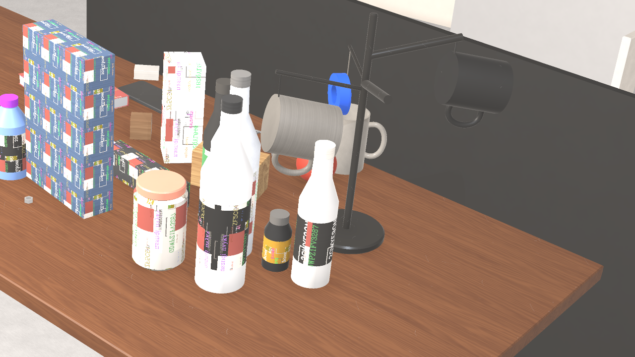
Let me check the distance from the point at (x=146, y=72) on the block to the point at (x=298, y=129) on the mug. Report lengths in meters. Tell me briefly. ~0.75 m
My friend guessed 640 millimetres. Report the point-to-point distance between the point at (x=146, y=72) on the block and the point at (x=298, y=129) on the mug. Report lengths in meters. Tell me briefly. The distance is about 0.75 m.
